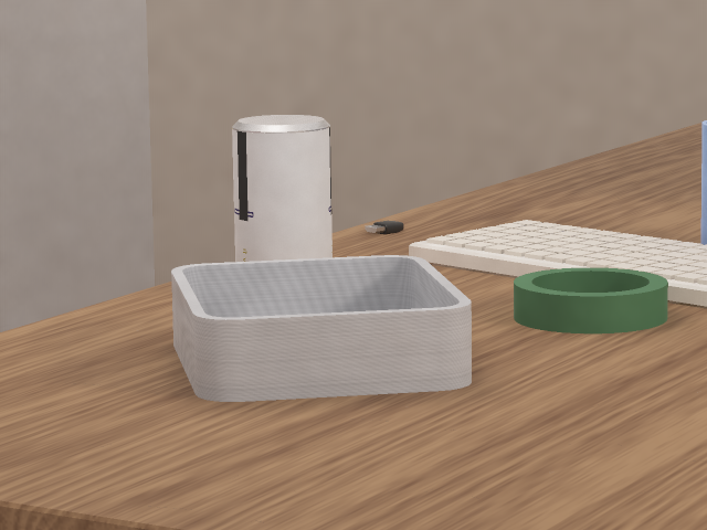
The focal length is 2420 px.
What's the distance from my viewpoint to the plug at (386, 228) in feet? 6.2 feet
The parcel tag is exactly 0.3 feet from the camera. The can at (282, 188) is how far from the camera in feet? 5.3 feet
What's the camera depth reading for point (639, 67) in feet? 17.8 feet
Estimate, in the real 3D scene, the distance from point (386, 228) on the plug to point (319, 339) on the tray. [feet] 1.8 feet
